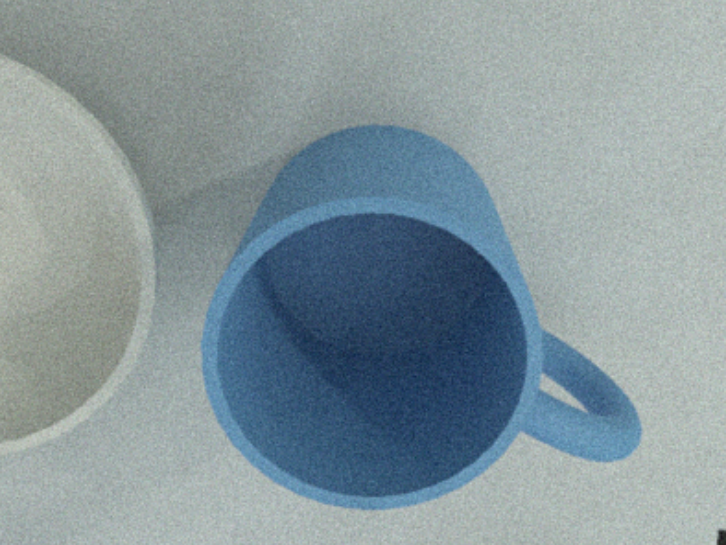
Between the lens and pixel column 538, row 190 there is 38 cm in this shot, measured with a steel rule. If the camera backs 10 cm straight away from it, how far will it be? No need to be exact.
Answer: 48 cm
